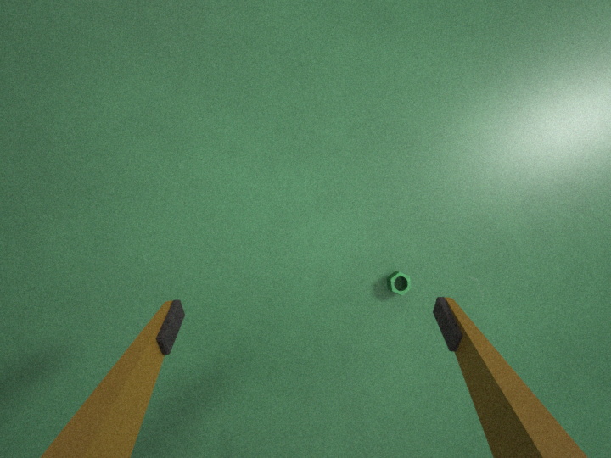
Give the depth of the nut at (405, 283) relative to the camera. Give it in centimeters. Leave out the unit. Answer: 15.3
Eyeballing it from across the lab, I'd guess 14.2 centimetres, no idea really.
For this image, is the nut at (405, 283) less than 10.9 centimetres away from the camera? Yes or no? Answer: No.
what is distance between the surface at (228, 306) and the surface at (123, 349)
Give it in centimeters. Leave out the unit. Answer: 4.5
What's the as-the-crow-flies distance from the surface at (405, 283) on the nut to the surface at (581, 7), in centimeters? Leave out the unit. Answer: 19.5
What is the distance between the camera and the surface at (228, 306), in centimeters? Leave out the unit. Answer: 14.1
